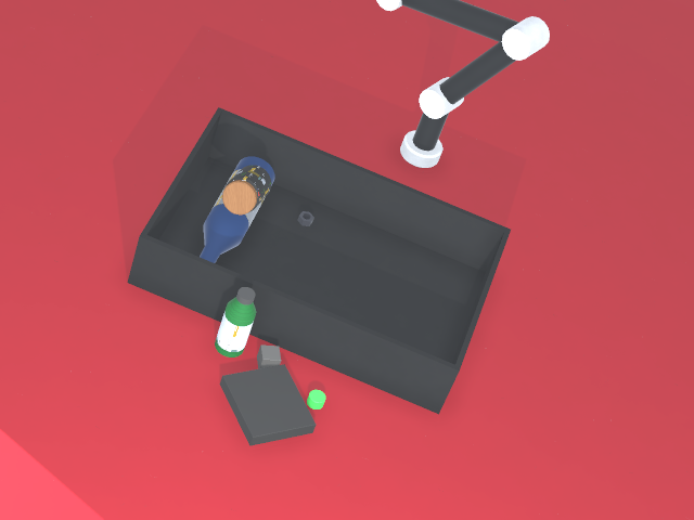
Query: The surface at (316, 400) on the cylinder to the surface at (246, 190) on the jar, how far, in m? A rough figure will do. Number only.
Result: 0.4
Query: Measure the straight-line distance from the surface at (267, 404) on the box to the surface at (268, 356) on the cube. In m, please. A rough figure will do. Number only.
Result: 0.1
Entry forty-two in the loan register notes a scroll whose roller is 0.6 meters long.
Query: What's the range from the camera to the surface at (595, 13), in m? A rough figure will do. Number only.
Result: 4.1
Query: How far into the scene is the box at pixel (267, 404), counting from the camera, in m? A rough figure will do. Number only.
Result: 3
